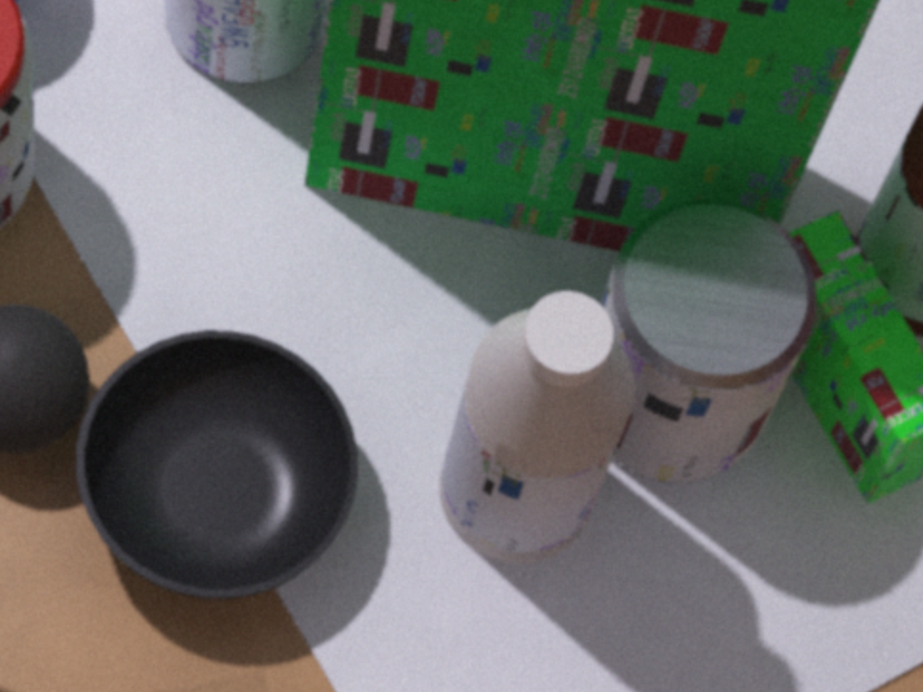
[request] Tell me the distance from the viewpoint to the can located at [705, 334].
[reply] 1.36 meters
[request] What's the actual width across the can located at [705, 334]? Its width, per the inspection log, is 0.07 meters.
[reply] 0.07 meters
